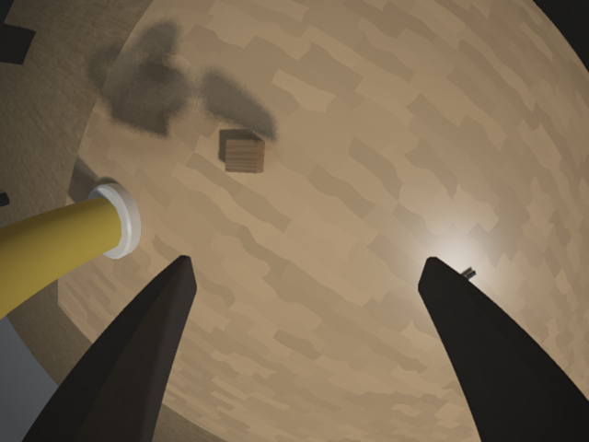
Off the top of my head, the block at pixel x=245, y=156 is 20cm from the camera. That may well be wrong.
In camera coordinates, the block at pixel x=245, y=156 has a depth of 19.5cm.
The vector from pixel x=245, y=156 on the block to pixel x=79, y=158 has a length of 25.8cm.
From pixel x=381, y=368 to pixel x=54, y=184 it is 181.4cm.
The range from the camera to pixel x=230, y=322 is 26.3cm.
